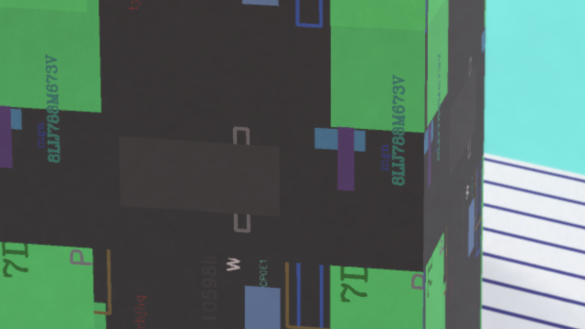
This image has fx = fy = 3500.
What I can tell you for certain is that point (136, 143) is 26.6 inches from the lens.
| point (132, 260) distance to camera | 26.9 inches. |
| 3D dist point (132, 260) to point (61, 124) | 1.2 inches. |
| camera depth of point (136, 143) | 26.6 inches. |
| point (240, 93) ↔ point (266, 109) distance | 0.2 inches. |
